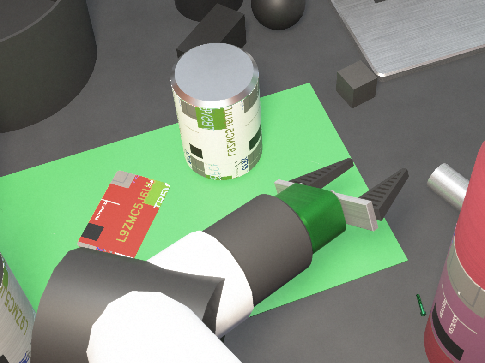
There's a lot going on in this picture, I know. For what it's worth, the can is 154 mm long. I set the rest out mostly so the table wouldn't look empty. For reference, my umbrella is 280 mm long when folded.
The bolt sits 823 mm from the camera.
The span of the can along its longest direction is 154 mm.
